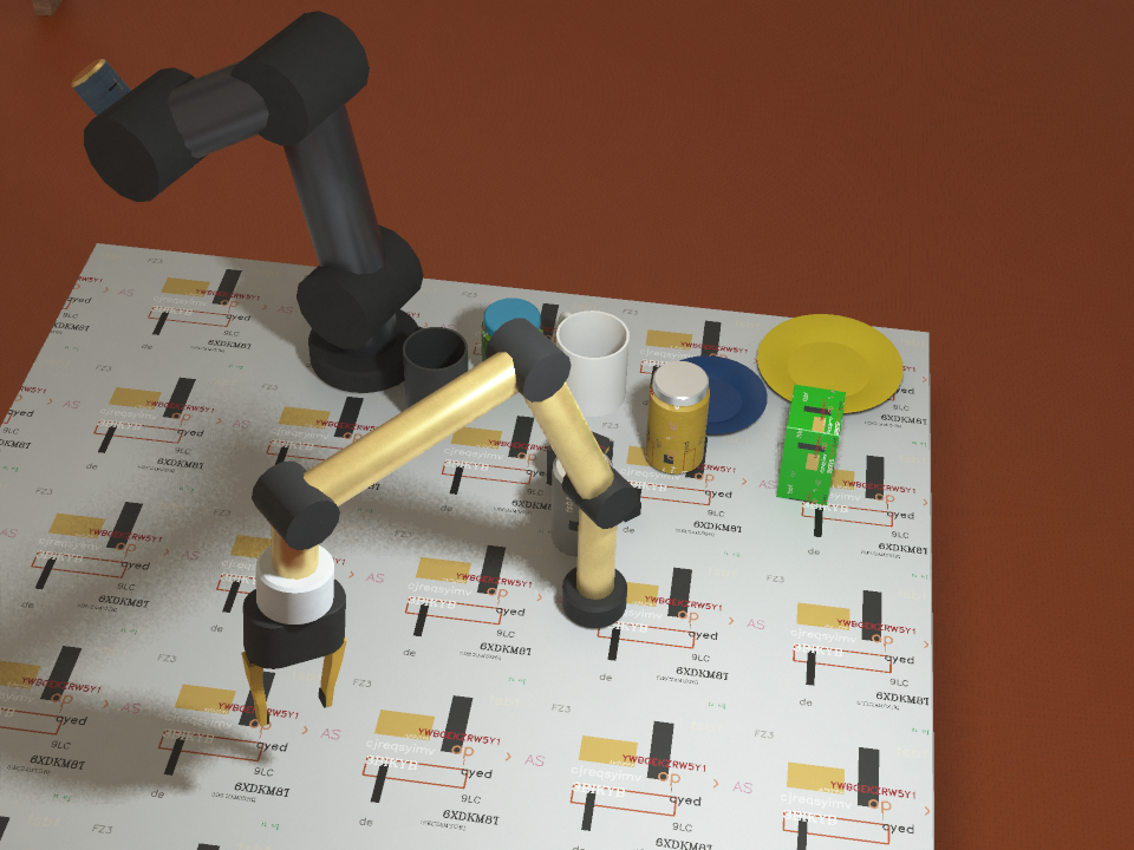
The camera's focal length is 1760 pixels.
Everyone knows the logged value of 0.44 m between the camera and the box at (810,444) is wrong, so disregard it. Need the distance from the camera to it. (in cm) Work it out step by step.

Physical size ≈ 13.6 cm
Edges: (801, 501), (820, 389)
Size in the image = √((820 − 801)² + (501 − 389)²) = 114 px
Distance = focal length × physical size / size in the image = 1760 × 13.6 / 114 = 210.0 cm
